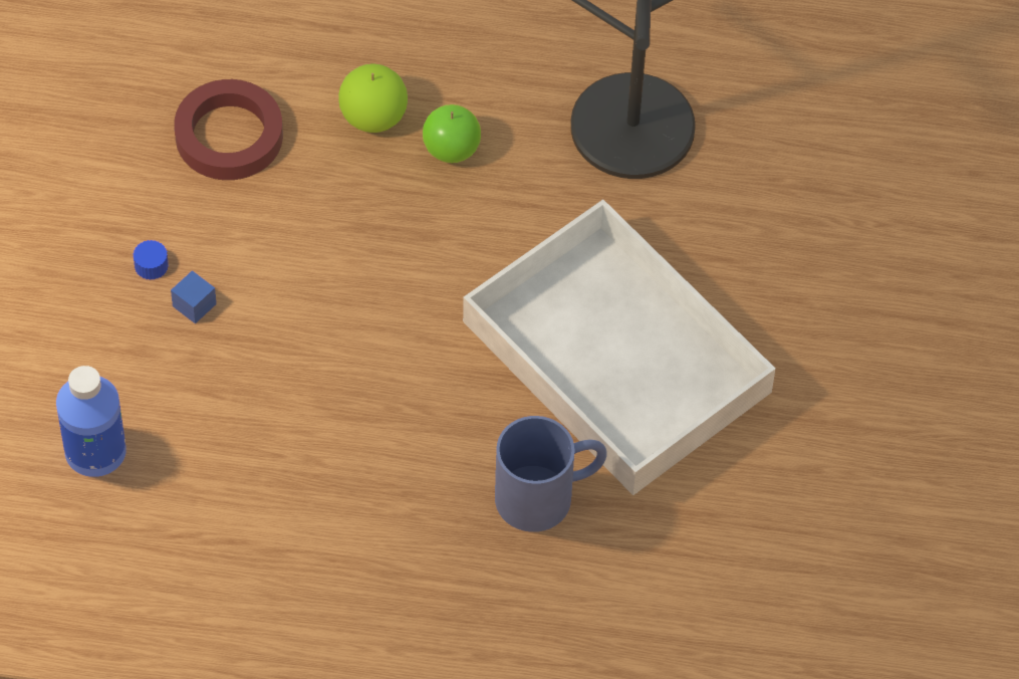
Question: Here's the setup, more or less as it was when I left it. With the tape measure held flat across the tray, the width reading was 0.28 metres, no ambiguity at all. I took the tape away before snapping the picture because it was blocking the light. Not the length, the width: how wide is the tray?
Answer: 0.28 metres

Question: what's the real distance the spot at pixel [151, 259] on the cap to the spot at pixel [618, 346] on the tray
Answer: approx. 0.49 metres

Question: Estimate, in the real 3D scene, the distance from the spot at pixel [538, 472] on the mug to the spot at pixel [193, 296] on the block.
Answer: approx. 0.4 metres

